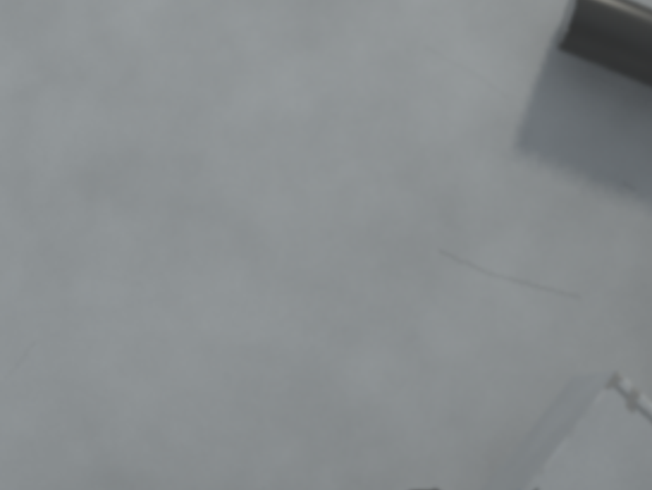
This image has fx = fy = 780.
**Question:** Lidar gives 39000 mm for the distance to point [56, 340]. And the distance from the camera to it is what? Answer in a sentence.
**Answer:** 39000 mm can't be right. It looks like about 200 mm.

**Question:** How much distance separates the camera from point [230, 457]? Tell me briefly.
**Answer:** 194 mm, roughly.

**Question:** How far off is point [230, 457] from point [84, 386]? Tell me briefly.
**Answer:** Estimated: 43 mm.

